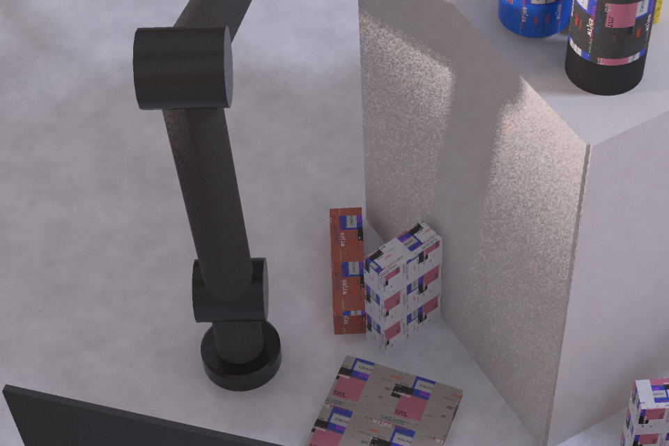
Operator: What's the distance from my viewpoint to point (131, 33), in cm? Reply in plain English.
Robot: The depth is 222 centimetres.
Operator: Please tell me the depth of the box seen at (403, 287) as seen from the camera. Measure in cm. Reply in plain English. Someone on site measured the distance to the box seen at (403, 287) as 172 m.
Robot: It looks closer to 172 centimetres, so I'd double-check that 172 m.
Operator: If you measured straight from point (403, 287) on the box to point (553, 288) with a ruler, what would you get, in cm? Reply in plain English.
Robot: Close to 28 centimetres.
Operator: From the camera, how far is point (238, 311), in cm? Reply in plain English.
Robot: Estimated at 166 centimetres.
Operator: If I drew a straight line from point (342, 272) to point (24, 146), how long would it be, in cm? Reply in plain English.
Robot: Looks like 56 centimetres.
